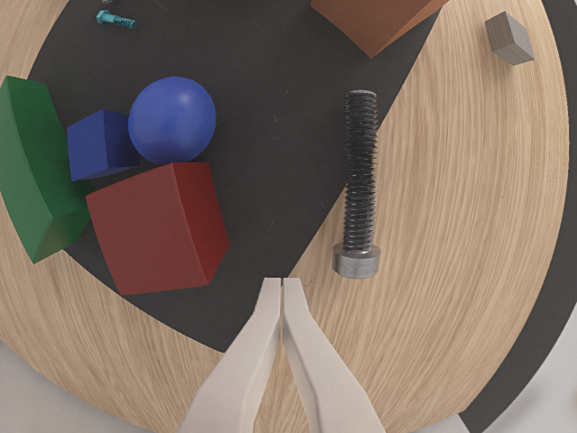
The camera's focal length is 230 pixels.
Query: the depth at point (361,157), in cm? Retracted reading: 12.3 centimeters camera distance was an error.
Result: about 9.6 cm
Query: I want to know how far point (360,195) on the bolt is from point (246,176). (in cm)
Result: about 5.6 cm
